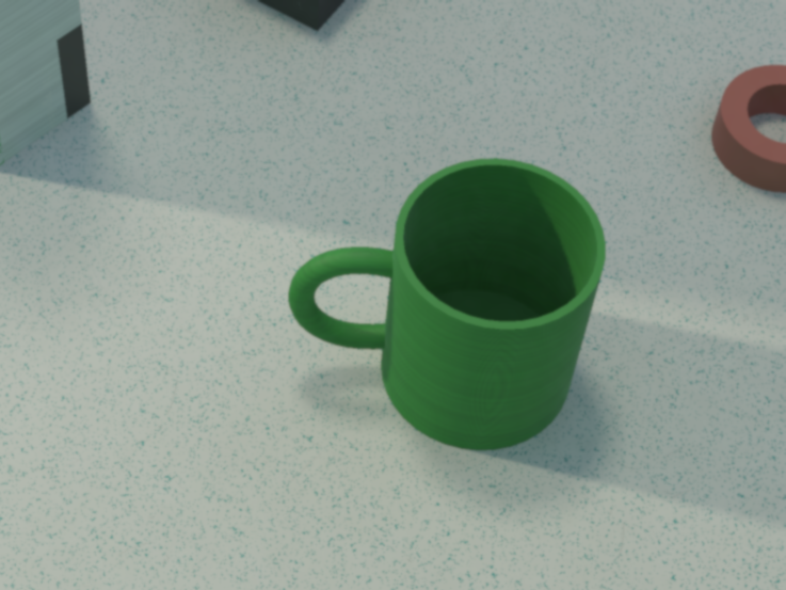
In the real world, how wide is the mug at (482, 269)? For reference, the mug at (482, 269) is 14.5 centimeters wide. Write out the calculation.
True size ≈ 14.5 cm (given)
There's nothing to calculate: the width is 14.5 cm.
